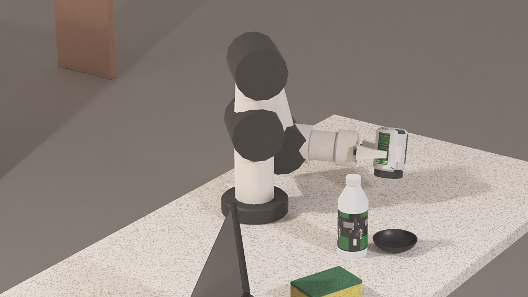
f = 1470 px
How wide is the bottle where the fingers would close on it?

0.06 meters

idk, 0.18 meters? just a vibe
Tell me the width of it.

0.06 meters

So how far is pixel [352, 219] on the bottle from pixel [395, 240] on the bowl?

0.14 meters

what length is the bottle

0.17 meters

